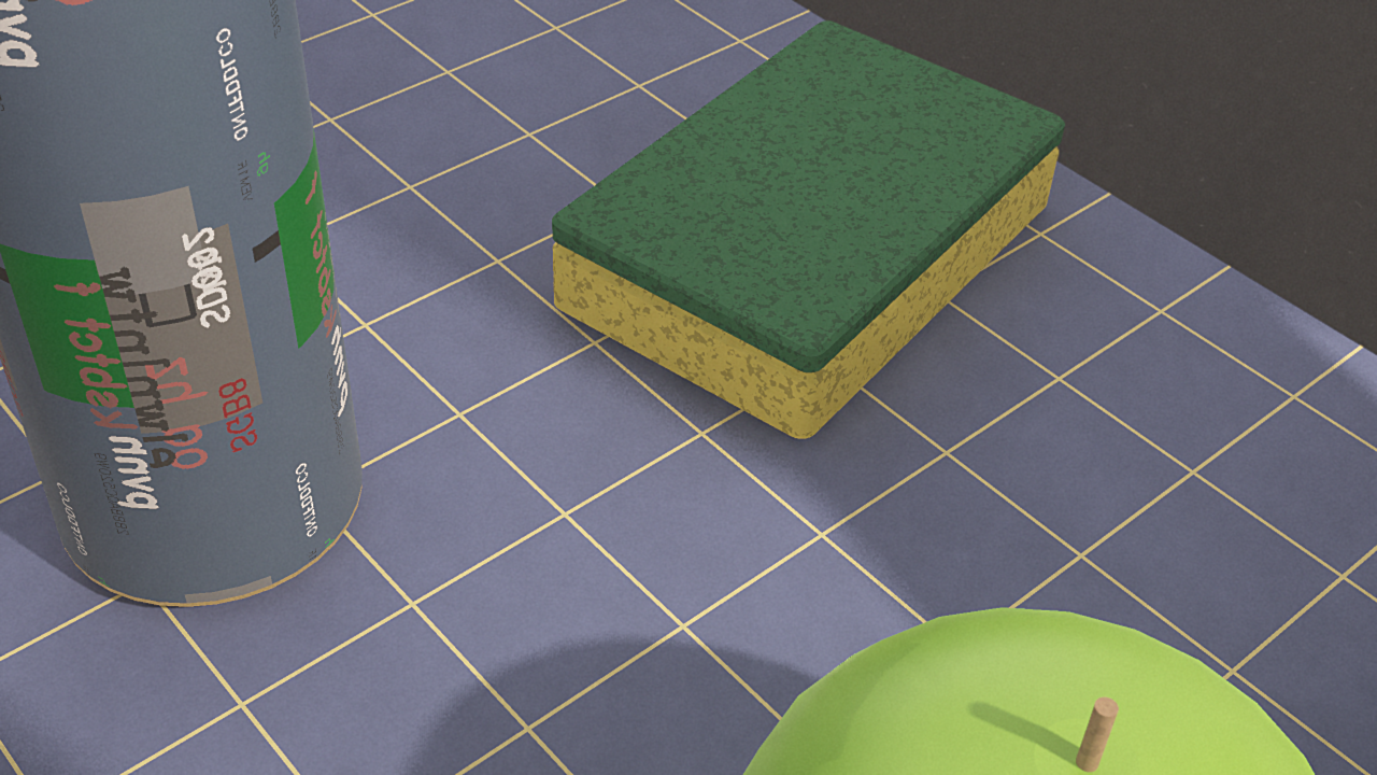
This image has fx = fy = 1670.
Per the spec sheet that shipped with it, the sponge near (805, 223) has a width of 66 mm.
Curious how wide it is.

66 mm.

